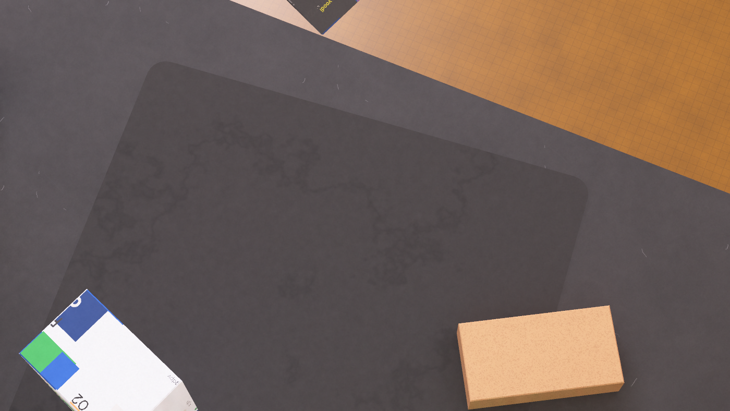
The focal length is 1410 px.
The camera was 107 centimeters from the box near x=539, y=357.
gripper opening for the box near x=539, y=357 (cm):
7
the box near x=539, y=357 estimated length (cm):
12
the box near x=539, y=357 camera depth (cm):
107
